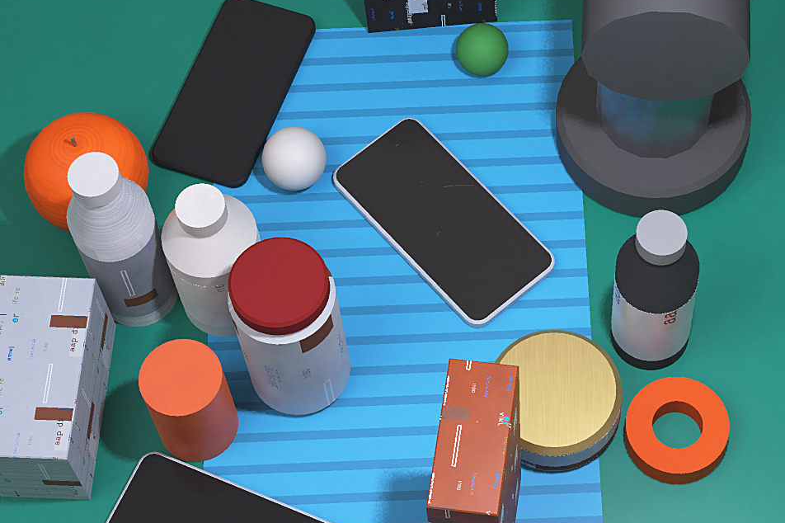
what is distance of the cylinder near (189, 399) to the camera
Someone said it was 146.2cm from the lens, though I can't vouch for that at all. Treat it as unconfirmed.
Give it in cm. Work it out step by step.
Actual span: about 4.8 cm
Opposite edges: (151, 416), (226, 384)
Span in the image = sqrt((226 - 151)^2 + (416 - 384)^2) = 82 px
Focal length: about 2030 px
Distance = focal length * actual span / span in the image = 2030 * 4.8 / 82 = 118.8 cm
